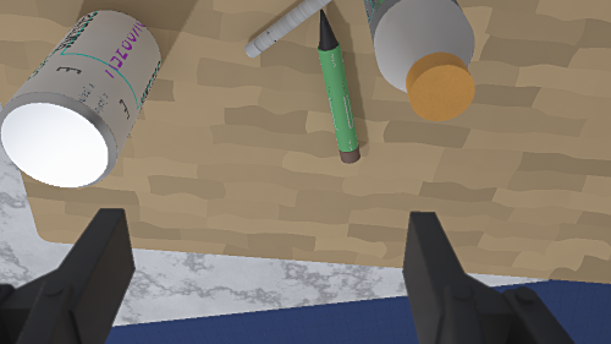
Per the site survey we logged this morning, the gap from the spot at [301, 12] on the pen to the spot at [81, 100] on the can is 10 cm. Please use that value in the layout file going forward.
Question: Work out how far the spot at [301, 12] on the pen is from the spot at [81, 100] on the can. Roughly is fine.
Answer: 10 cm

